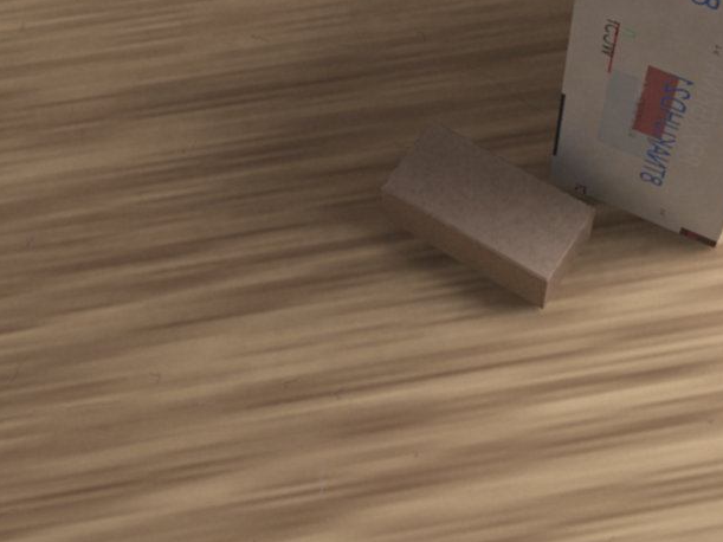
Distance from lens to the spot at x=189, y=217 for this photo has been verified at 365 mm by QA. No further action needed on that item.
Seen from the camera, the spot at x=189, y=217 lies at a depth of 365 mm.
